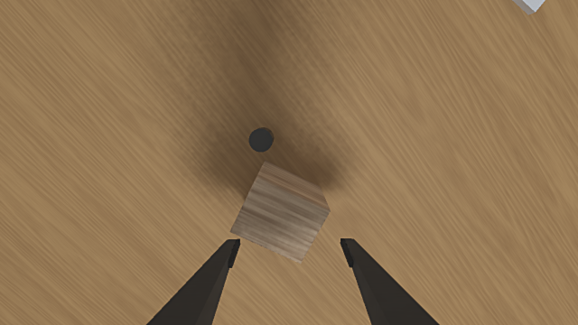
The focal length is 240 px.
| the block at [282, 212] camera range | 0.15 metres. |
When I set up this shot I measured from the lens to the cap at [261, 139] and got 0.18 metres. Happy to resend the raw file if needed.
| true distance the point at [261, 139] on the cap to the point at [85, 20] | 0.16 metres. |
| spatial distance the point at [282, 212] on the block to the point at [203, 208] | 0.09 metres. |
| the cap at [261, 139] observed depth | 0.18 metres. |
